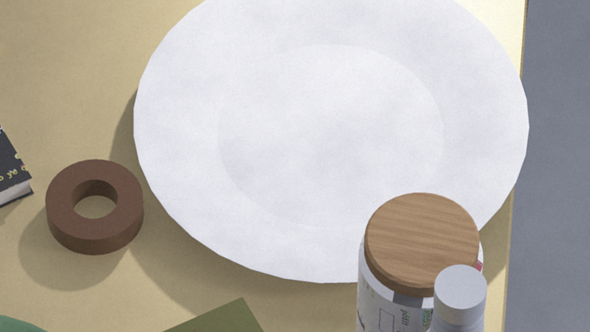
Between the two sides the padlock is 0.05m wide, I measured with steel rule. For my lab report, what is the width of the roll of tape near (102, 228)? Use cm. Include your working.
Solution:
Distance: about 194.7 cm
Opposite edges: (46, 211), (143, 203)
Apparent size = sqrt((143 - 46)^2 + (211 - 203)^2) = 97 px
Focal length: about 2910 px
Real size = distance * apparent size / focal length = 194.7 * 97 / 2910 = 6.5 cm
